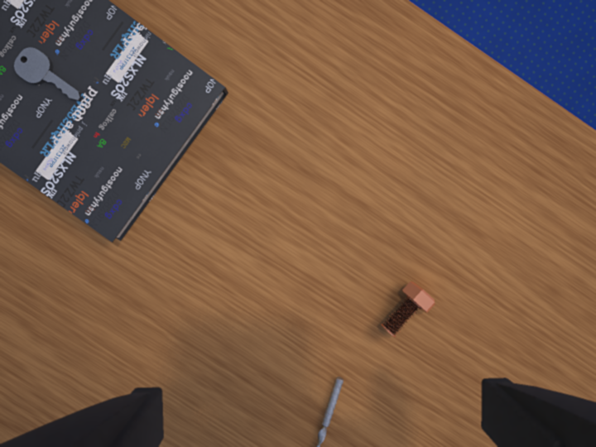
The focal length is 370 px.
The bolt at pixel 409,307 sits 22.8 cm from the camera.
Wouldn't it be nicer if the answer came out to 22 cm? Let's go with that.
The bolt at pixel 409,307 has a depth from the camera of 22.8 cm.
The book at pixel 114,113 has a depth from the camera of 22.2 cm.
